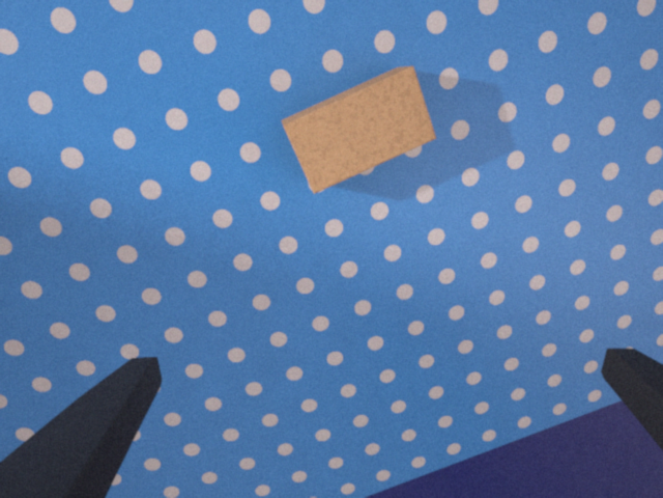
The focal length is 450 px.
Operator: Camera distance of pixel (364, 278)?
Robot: 248 millimetres
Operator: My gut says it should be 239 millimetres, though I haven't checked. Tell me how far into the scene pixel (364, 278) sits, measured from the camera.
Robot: 248 millimetres
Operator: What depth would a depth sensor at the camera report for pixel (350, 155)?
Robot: 196 millimetres
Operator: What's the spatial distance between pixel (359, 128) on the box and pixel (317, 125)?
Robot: 18 millimetres
